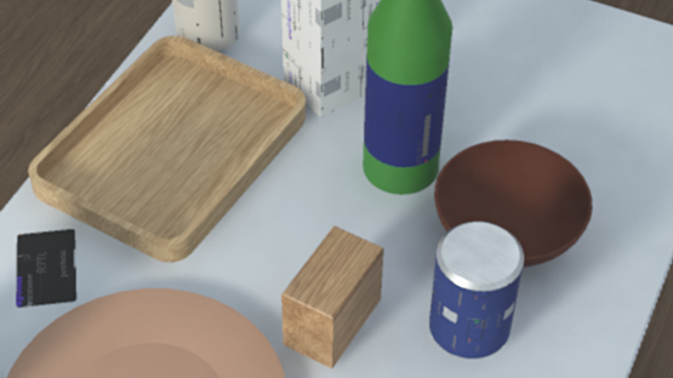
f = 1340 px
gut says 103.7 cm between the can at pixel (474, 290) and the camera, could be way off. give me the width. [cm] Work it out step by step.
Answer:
Distance ≈ 113.4 cm
Endpoints: (433, 283), (516, 297)
Size in pixels = √((516 - 433)² + (297 - 283)²) = 84 px
Actual size = distance · size in pixels / focal length = 113.4 · 84 / 1340 = 7.1 cm
